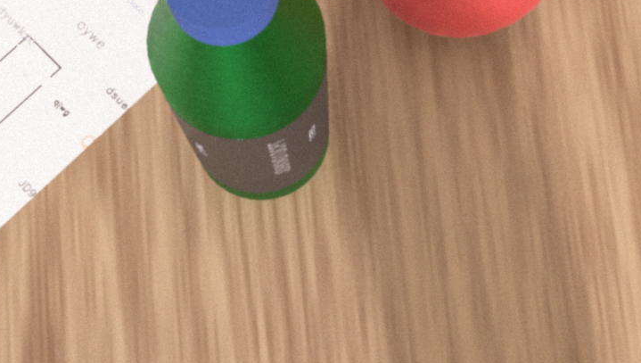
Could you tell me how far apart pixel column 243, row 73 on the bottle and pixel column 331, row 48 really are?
15 cm.

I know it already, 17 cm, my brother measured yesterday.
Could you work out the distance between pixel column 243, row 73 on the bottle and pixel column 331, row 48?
17 cm.

